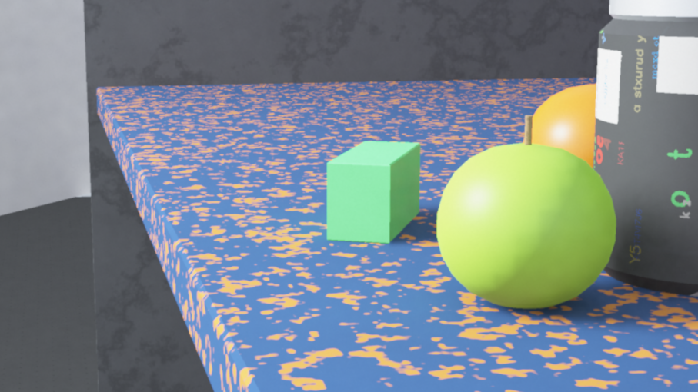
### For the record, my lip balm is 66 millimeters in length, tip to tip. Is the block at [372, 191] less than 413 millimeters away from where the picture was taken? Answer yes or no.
no

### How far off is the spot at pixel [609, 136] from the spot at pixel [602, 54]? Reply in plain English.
Straight-line distance, the spot at pixel [602, 54] to the spot at pixel [609, 136]: 31 millimeters.

